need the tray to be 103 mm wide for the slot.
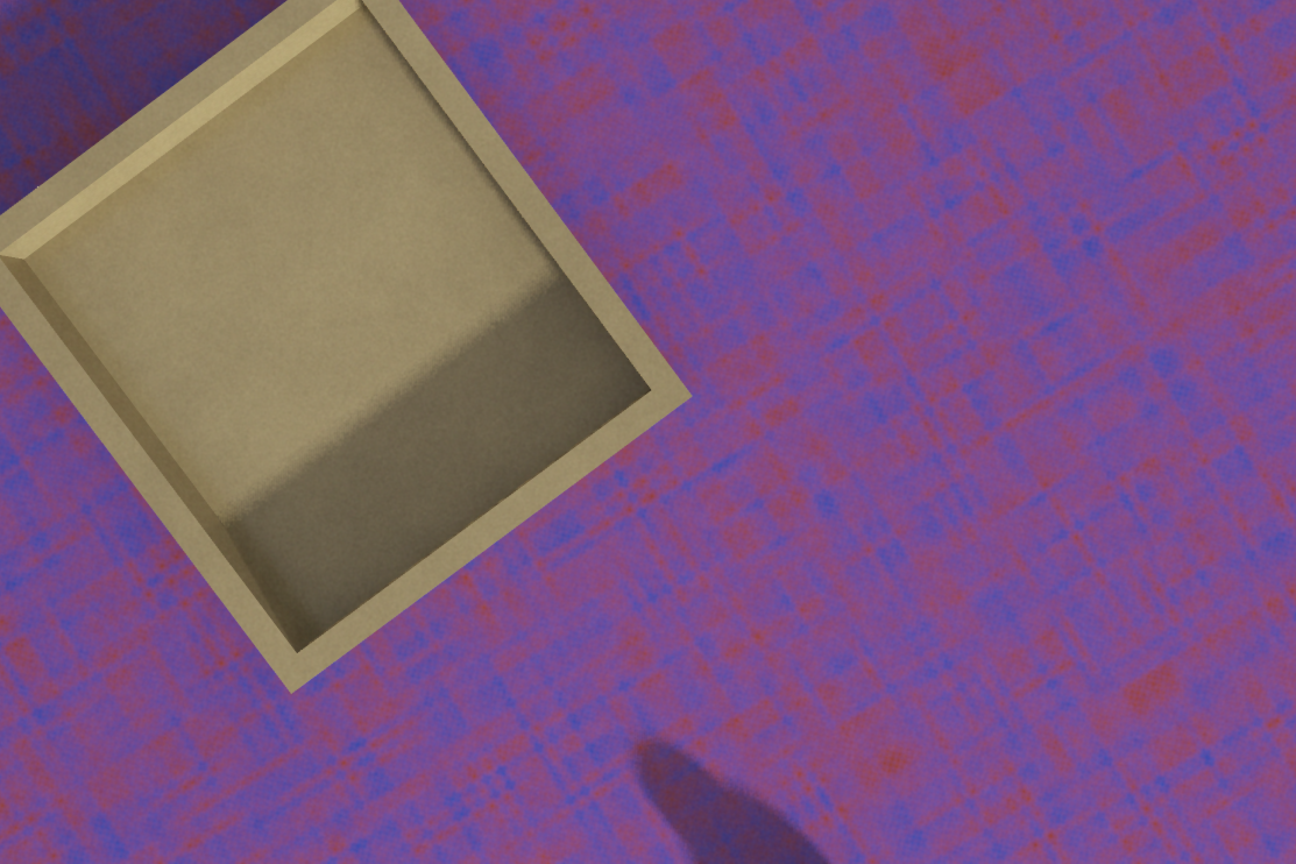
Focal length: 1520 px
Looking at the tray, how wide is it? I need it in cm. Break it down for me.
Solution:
Distance ≈ 30.7 cm
Edges: (124, 471), (525, 171)
Size in the image = sqrt((525 - 124)^2 + (471 - 171)^2) = 501 px
Actual size = distance * size in the image / focal length = 30.7 * 501 / 1520 = 10.1 cm
